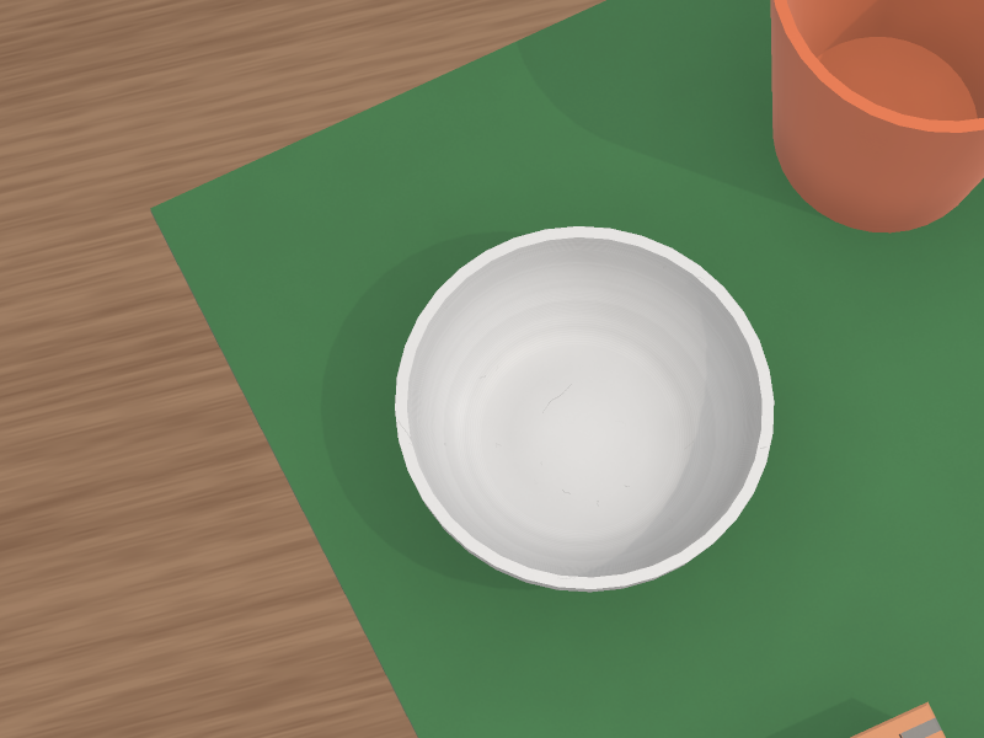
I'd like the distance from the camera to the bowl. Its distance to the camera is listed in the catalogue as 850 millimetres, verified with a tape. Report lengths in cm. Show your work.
Distance from the camera ≈ 85.0 cm (as stated)
Answer: 85.0 cm
